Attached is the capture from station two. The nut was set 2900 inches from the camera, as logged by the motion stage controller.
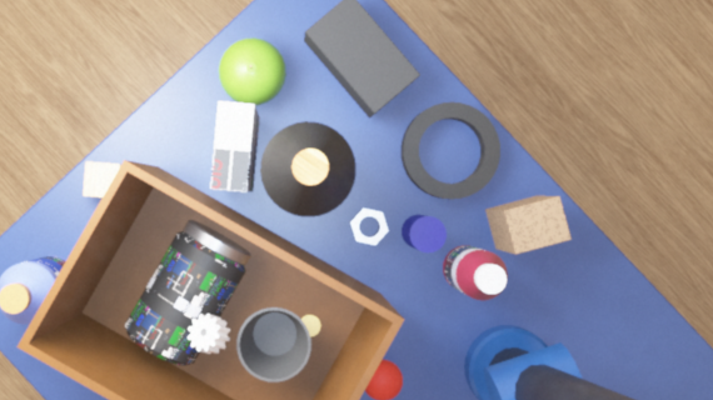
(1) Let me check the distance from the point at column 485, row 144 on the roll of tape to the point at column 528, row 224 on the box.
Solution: About 4.6 inches, straight-line.
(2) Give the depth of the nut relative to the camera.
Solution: 2900 inches can't be right. It looks like about 40.7 inches.
